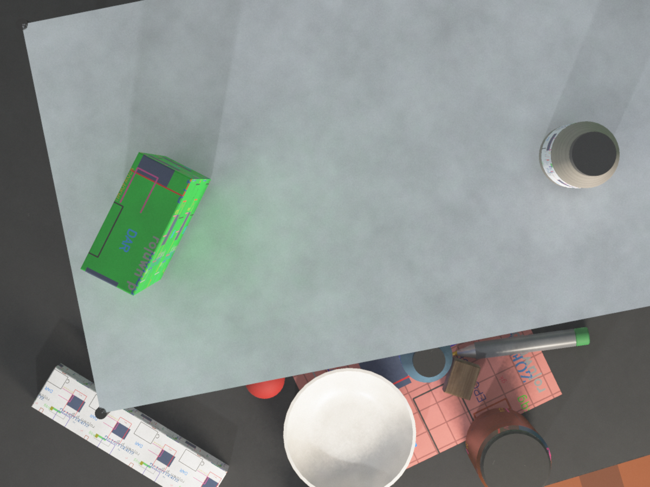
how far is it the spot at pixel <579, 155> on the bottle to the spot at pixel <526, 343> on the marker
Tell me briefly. About 55.5cm, straight-line.
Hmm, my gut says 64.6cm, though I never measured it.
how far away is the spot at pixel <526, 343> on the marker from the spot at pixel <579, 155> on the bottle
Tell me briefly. Around 55.5cm, point to point.
